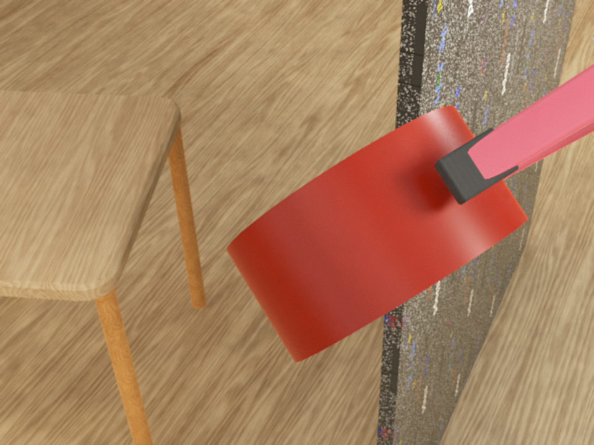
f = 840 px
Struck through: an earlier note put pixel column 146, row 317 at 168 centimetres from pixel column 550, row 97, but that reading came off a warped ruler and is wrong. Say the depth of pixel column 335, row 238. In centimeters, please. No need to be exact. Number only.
26
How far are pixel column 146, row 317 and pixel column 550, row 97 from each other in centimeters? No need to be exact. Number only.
142
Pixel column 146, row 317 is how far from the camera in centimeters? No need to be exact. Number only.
162
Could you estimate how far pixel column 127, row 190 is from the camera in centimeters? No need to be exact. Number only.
117
